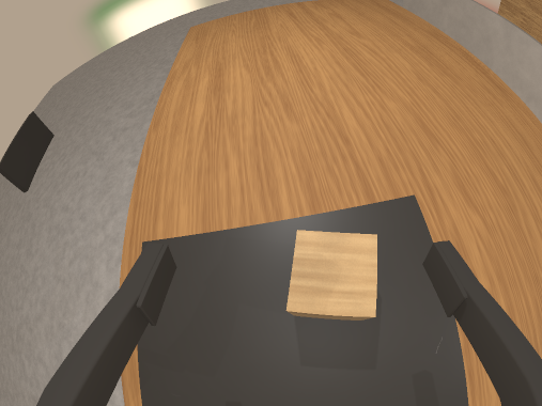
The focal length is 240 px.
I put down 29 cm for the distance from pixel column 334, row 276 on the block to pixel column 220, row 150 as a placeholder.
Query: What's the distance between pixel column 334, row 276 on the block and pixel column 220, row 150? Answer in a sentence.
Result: Going straight from pixel column 334, row 276 on the block to pixel column 220, row 150 covers 19.5 cm.
